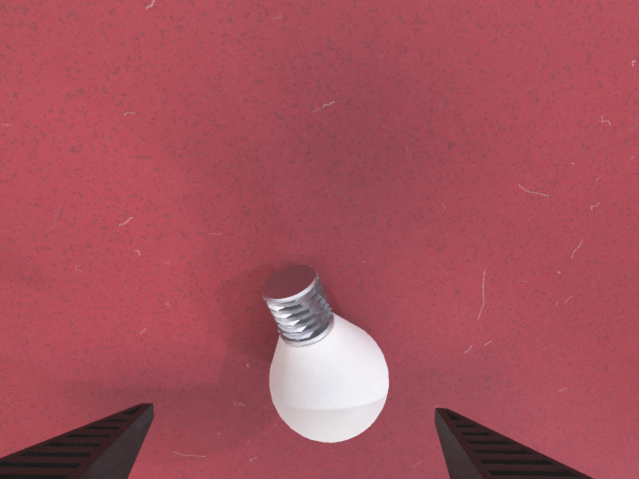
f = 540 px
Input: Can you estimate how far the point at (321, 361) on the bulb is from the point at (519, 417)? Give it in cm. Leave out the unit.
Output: 11.3
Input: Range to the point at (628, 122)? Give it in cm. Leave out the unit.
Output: 16.6
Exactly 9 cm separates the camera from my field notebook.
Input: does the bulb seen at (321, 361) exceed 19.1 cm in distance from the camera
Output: No
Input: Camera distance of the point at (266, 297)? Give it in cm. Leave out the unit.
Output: 14.6
